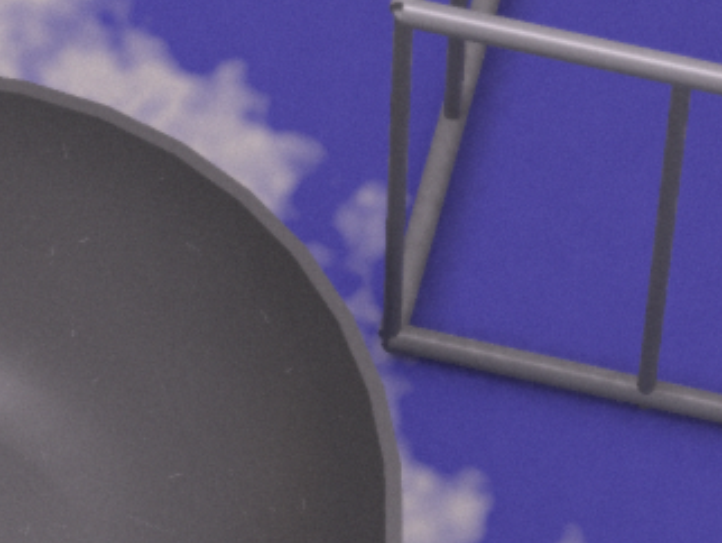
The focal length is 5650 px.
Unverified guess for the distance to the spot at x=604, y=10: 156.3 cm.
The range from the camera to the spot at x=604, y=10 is 111.8 cm.
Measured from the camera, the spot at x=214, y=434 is 105.2 cm away.
